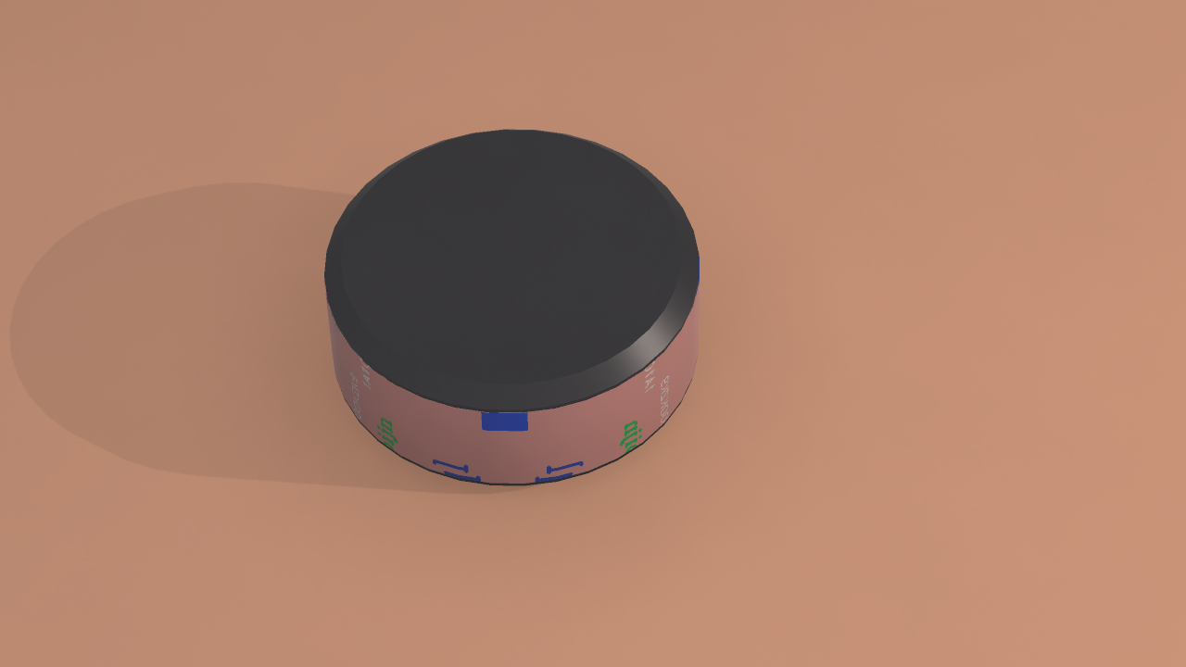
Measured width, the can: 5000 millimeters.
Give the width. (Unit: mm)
I think there's been a mix-up: it looks like 83 millimeters, not 5000 millimeters.
